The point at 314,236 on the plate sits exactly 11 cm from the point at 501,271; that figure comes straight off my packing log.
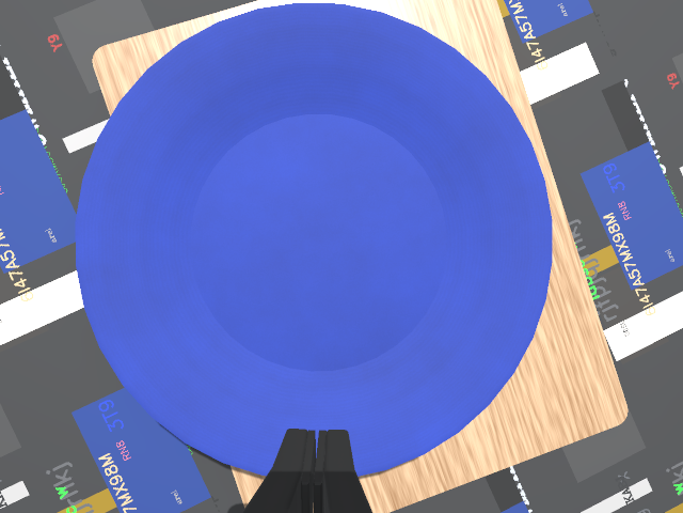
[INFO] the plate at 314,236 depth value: 30.4 cm.
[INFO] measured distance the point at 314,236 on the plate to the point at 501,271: 11 cm.
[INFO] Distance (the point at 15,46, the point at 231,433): 24.9 cm.
